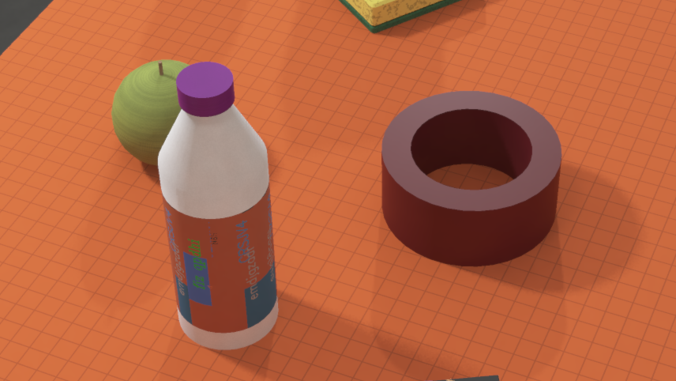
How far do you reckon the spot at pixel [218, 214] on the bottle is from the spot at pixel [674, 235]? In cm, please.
Roughly 30.9 centimetres
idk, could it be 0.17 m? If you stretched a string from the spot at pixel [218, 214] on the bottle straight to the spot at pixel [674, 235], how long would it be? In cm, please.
Roughly 30.9 centimetres
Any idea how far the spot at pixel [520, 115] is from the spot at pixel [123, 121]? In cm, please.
Roughly 25.4 centimetres
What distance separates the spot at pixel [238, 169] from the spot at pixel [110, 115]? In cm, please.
Roughly 26.7 centimetres
